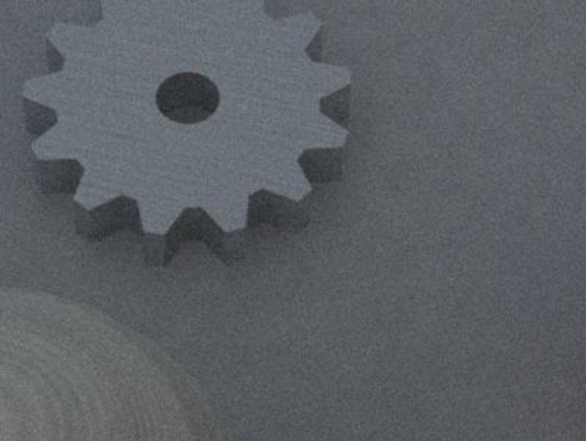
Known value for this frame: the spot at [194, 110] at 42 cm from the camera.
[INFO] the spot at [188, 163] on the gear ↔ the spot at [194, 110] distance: 2 cm
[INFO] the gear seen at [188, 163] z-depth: 40 cm
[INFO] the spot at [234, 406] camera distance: 39 cm
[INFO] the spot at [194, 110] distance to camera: 42 cm
